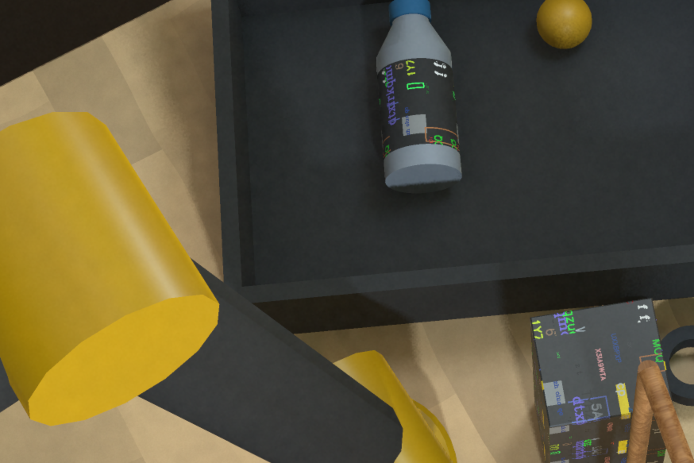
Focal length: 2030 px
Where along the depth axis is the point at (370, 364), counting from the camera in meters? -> approximately 1.28 m
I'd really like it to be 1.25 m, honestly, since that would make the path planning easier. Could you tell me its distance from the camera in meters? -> approximately 1.28 m
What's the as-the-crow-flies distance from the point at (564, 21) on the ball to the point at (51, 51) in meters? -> approximately 0.71 m
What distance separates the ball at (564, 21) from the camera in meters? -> approximately 1.44 m
